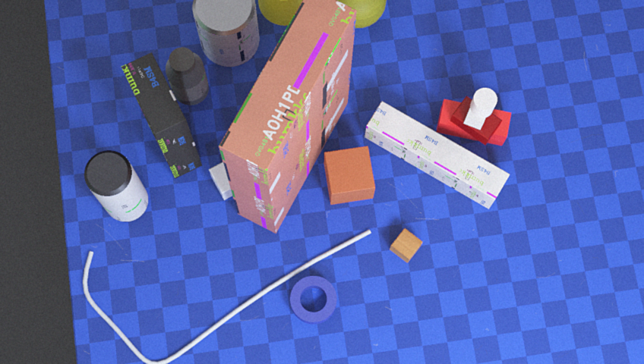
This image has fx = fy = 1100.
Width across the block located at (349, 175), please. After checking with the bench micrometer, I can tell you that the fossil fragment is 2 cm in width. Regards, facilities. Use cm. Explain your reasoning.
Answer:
Distance ≈ 129.7 cm
Opposite edges: (327, 178), (372, 171)
Apparent span = √((372 − 327)² + (178 − 171)²) = 46 px
Real span = distance × apparent span ÷ focal length = 129.7 × 46 ÷ 1100 = 5.4 cm
